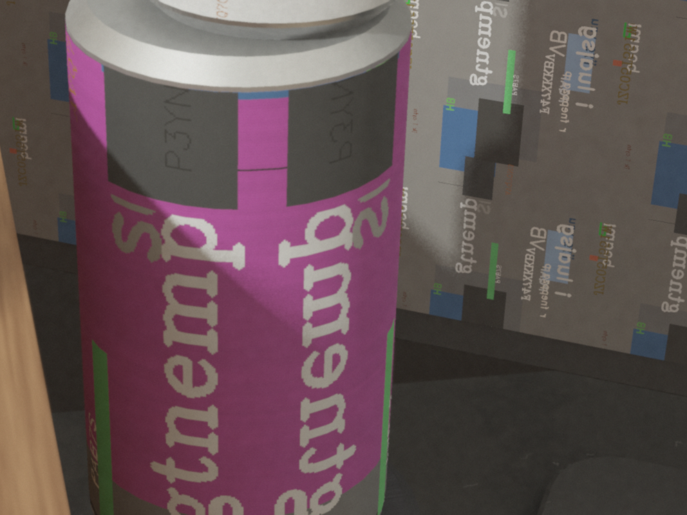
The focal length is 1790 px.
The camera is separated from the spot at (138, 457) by 36.3 cm.
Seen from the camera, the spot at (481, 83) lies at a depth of 49.2 cm.
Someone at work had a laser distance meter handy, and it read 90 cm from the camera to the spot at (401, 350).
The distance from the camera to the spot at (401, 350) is 90 cm.
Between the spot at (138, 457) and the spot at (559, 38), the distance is 18.2 cm.
